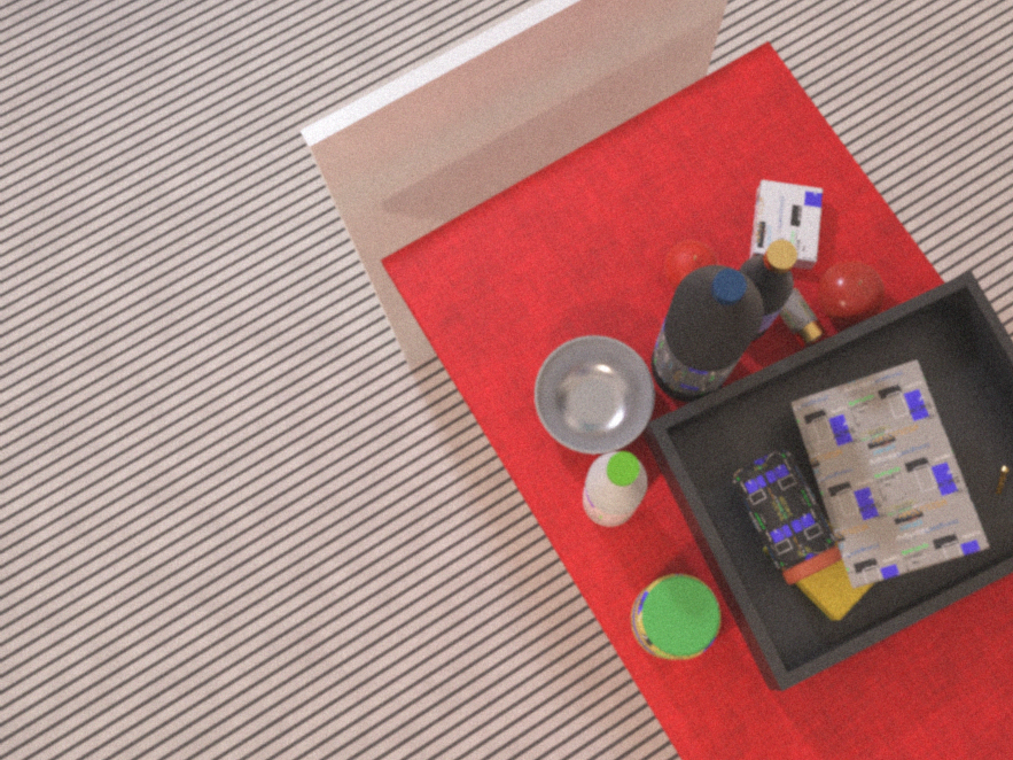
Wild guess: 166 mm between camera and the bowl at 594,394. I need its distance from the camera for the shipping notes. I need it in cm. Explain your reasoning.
Physical size ≈ 13.0 cm
Opposite edges: (552, 352), (636, 436)
Size in the image = √((636 − 552)² + (436 − 352)²) = 119 px
Focal length ≈ 1210 px
Depth = focal length × physical size / size in the image = 1210 × 13.0 / 119 = 132.2 cm
